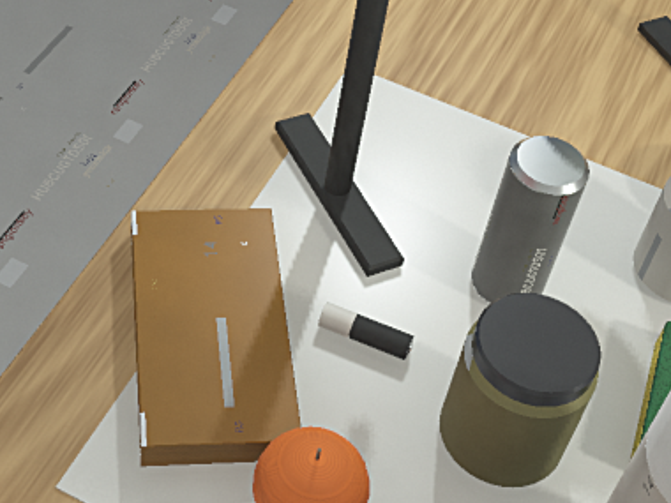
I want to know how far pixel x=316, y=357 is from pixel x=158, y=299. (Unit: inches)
Straight line: 4.6 inches.
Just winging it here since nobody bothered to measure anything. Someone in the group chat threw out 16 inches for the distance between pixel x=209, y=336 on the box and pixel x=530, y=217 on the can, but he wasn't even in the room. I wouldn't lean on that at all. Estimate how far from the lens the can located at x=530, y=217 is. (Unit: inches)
Around 34.8 inches.
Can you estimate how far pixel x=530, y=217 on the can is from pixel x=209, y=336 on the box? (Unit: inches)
Roughly 9 inches in a straight line.
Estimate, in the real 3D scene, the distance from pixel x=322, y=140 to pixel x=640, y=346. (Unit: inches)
Just about 11.1 inches.
